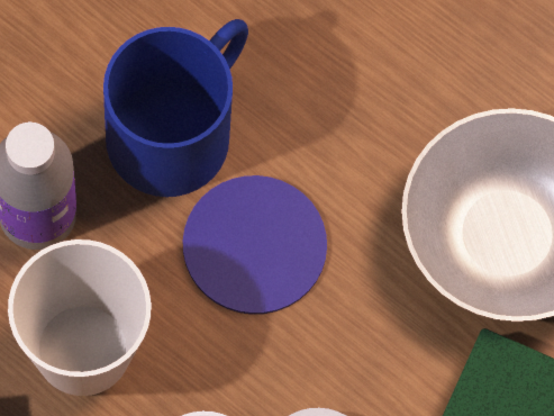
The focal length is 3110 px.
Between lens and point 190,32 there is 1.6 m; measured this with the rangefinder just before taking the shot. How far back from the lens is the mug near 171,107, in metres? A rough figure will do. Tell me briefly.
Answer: The z-distance from the camera to the mug near 171,107 is 1.7 m.
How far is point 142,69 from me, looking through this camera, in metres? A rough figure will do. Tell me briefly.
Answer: Measured from the camera, point 142,69 is 1.6 m away.
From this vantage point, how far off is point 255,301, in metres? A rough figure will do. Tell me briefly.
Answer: The range from the camera to point 255,301 is 1.6 m.
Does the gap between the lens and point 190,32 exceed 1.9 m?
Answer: no
